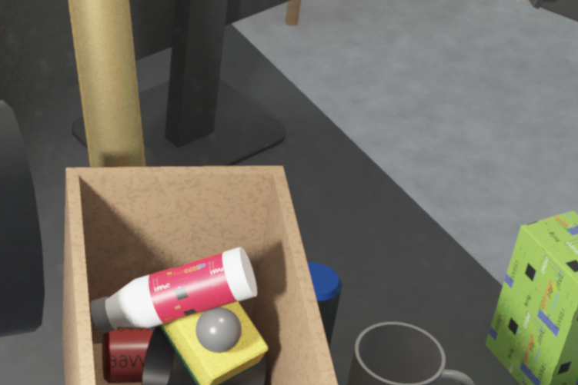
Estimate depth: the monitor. 1.65 m.
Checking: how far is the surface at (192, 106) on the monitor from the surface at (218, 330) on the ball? Close to 0.5 m.
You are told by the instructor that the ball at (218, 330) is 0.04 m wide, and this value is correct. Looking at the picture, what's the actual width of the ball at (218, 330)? 0.04 m wide.
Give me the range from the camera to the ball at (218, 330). The depth is 1.23 m.
